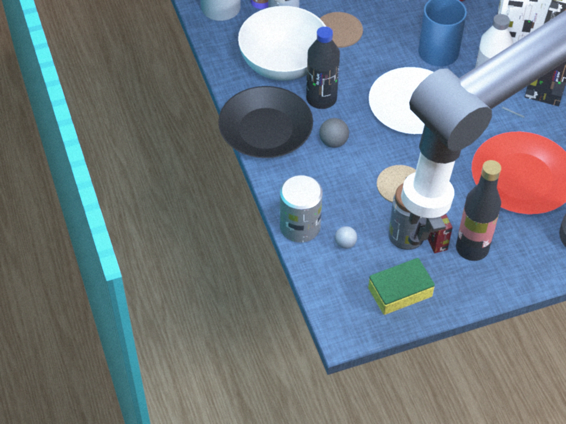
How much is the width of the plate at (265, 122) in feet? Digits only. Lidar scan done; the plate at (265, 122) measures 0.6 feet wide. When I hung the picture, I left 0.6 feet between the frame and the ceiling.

0.6

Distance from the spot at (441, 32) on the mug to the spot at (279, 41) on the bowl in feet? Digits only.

1.1

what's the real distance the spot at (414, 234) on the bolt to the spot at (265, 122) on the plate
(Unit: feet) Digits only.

2.2

